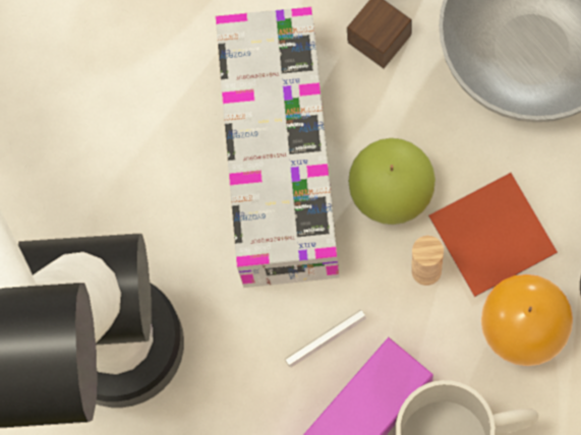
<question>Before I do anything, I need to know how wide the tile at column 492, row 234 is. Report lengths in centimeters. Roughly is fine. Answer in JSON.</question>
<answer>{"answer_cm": 8}</answer>
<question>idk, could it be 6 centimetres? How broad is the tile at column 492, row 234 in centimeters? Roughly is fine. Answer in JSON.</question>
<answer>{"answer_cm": 8}</answer>
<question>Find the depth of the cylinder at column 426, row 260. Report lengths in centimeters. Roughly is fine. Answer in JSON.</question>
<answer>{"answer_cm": 149}</answer>
